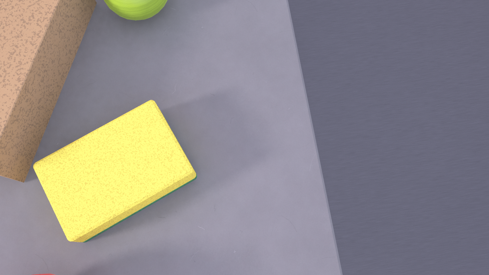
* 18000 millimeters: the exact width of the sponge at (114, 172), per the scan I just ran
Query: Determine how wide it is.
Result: It looks closer to 78 millimeters, so I'd double-check that 18000 millimeters.
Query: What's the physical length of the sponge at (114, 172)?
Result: approximately 113 millimeters
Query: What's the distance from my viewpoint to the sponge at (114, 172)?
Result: approximately 374 millimeters
